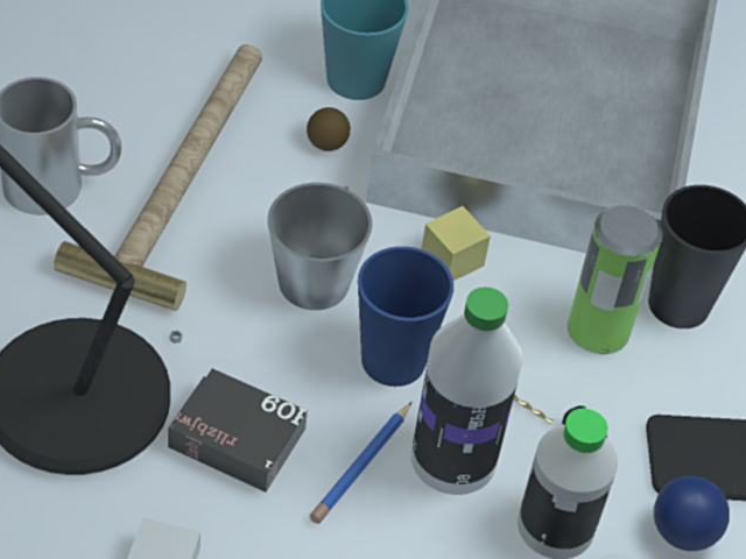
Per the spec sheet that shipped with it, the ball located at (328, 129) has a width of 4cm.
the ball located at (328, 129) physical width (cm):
4
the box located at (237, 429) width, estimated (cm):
9
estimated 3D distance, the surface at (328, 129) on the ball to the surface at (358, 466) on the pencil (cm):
36
